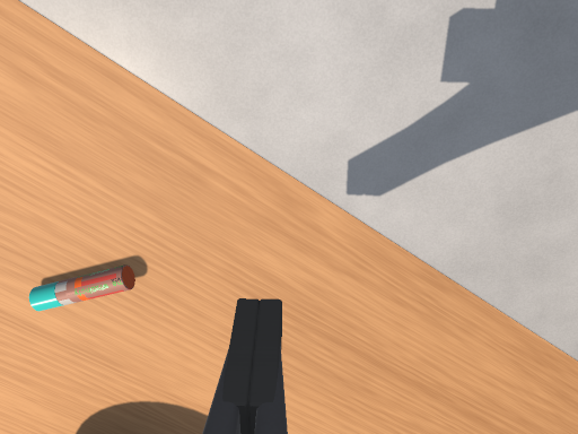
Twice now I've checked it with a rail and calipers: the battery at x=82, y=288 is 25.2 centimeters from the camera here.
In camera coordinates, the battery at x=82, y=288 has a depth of 25.2 centimeters.
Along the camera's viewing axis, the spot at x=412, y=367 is 28.8 centimeters out.
